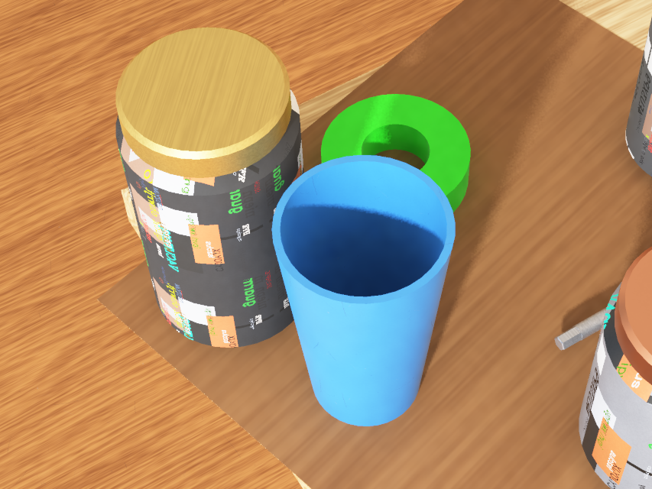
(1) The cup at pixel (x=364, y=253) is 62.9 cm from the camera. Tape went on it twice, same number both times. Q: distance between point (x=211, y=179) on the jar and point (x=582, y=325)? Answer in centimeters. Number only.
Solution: 20.9
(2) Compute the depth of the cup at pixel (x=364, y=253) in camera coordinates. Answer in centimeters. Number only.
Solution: 62.9
